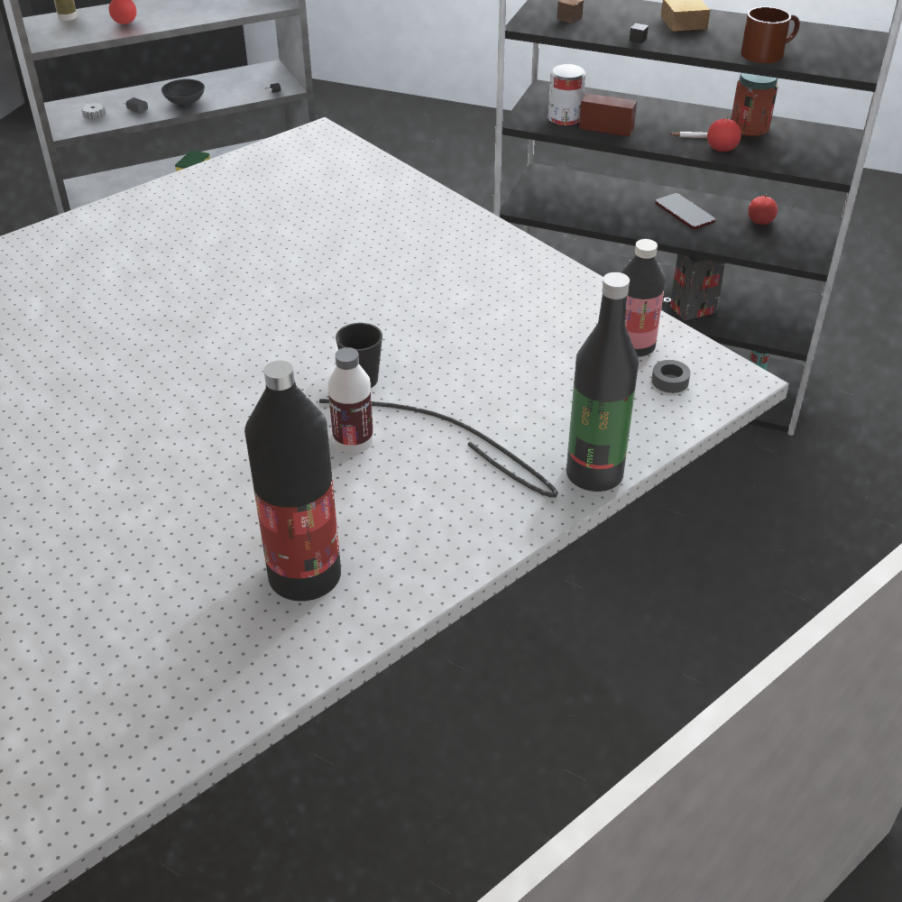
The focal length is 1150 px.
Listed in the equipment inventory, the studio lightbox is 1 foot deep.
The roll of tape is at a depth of 5.5 feet.
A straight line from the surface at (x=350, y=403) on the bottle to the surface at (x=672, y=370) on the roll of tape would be 1.6 feet long.
